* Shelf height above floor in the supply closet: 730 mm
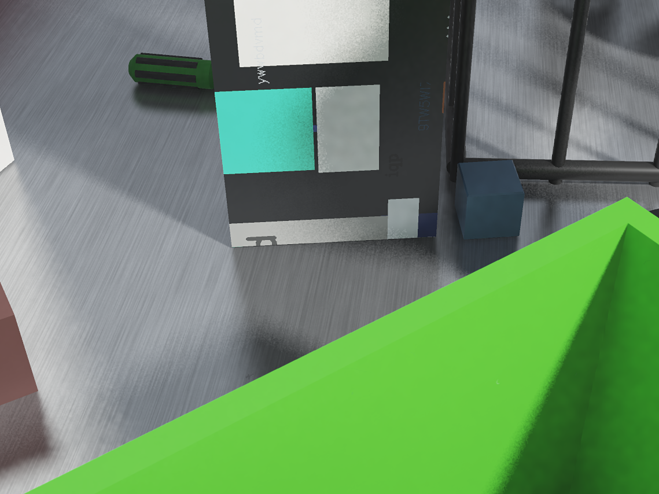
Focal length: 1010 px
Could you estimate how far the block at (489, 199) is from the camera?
426 mm
